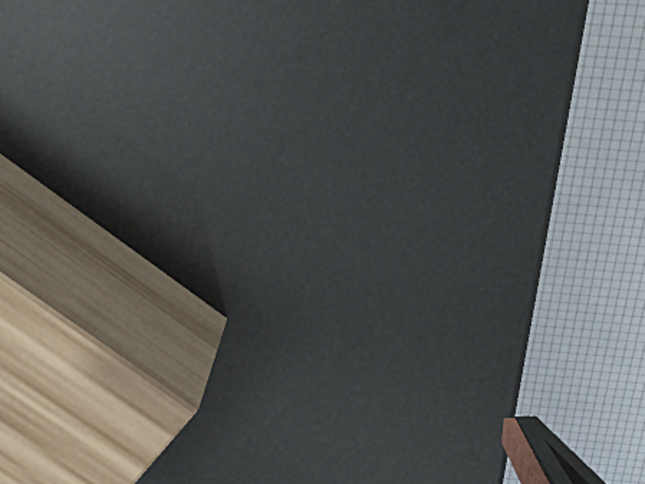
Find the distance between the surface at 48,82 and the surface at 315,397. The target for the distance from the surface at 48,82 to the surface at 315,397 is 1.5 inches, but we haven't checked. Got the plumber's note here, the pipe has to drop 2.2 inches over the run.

3.8 inches or so.

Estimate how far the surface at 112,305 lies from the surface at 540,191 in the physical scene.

3.8 inches or so.

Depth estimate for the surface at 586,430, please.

Close to 43.9 inches.

